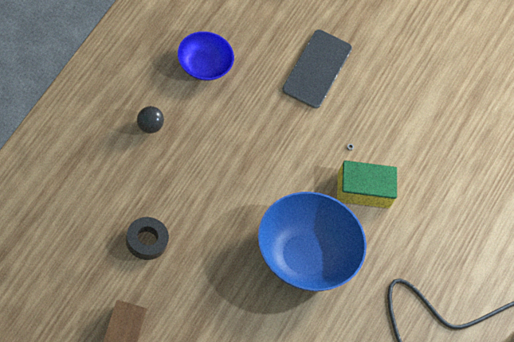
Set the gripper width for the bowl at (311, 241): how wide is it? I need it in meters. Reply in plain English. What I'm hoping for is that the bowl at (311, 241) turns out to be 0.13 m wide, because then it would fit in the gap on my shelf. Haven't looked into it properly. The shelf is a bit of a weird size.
Measured across, the bowl at (311, 241) comes to 0.16 m.
